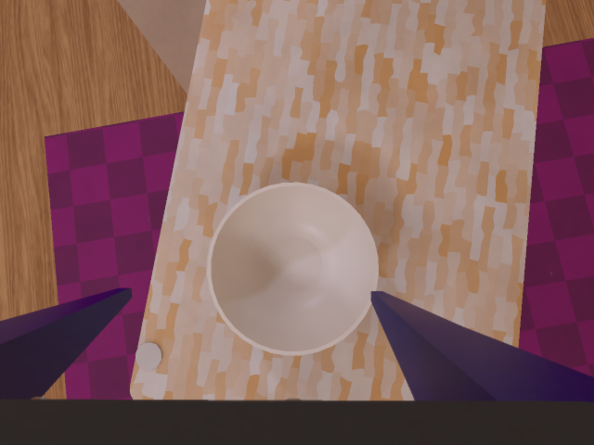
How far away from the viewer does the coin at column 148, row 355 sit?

It's 28.7 centimetres away.

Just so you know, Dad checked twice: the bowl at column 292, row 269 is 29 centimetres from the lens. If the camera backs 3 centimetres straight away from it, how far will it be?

It works out to 32 centimetres.

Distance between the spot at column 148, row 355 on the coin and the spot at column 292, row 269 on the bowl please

Straight line: 15.6 centimetres.

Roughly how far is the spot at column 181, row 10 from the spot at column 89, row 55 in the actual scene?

95.8 centimetres

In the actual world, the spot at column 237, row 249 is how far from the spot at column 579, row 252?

It comes to 31.6 centimetres.

